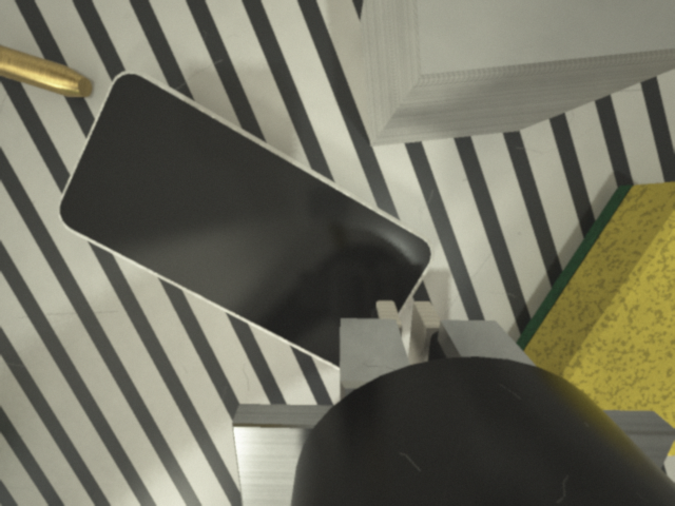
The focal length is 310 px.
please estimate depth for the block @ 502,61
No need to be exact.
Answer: The block @ 502,61 is at a depth of 6cm.
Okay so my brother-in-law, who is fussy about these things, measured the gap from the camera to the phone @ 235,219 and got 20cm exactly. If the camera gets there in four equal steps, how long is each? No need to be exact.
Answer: Going by the figure you gave, it's 5cm.
